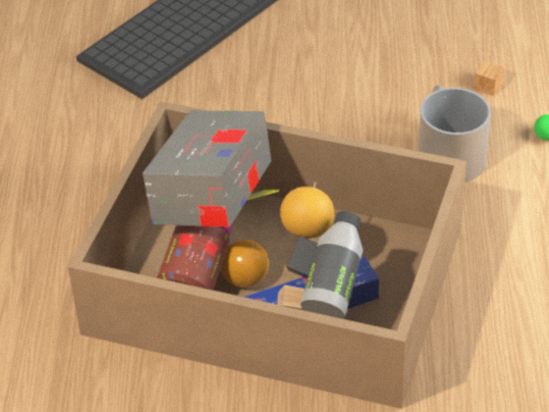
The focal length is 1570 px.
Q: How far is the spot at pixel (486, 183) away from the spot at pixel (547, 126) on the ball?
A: 0.12 metres
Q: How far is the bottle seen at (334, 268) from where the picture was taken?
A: 1.79 metres
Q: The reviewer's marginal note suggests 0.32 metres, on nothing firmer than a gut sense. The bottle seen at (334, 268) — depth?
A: 1.79 metres
